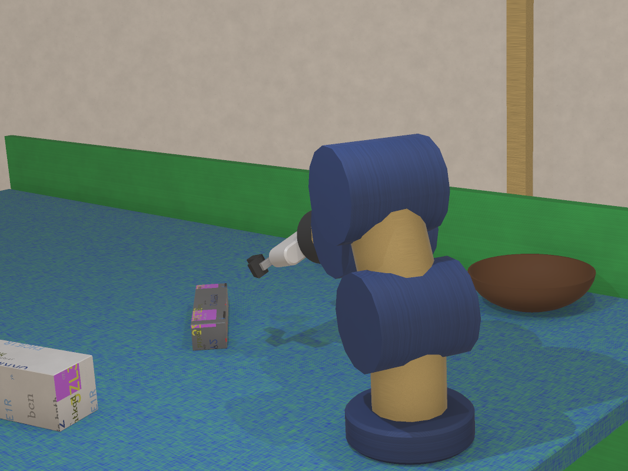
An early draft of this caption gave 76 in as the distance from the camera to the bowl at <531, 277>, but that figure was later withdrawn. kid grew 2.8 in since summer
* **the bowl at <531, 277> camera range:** 61.5 in
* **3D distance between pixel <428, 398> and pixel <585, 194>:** 113.7 in
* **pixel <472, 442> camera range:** 42.2 in
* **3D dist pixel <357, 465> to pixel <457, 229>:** 28 in
